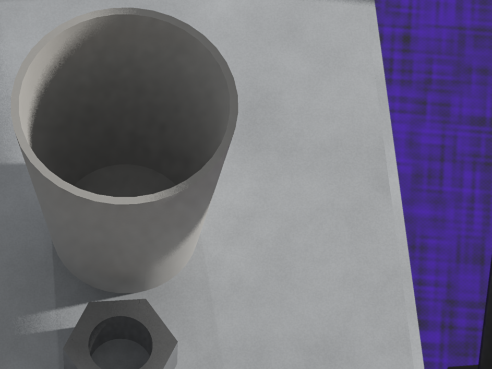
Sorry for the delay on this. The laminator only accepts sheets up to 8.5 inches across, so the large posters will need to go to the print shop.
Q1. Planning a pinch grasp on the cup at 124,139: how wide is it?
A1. around 3.2 inches

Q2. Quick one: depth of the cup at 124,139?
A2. around 45.8 inches

